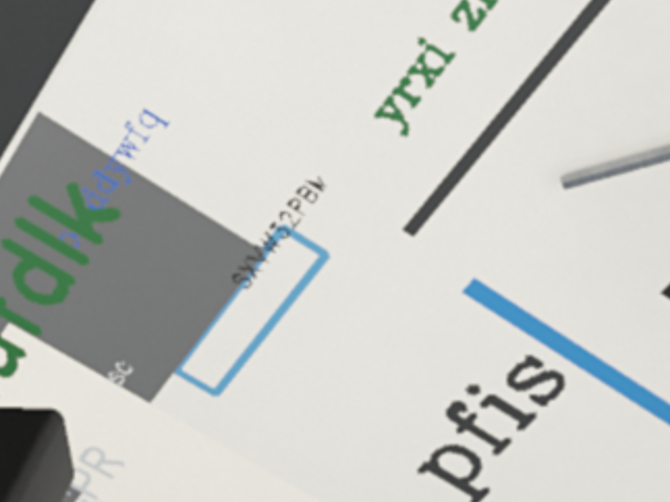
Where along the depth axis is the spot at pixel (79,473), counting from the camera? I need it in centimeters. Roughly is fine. 50cm
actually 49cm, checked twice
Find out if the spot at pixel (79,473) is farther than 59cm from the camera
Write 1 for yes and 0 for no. 0
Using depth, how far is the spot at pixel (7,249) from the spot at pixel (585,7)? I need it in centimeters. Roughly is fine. 21cm
